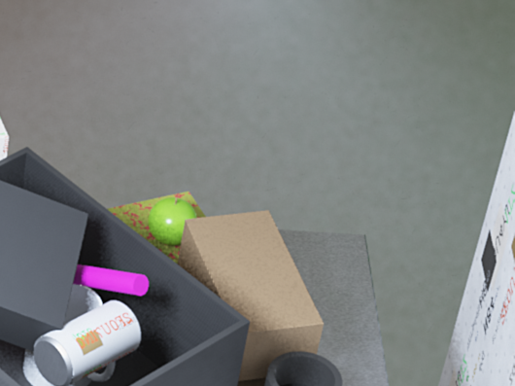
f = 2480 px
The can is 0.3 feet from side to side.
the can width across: 0.3 feet
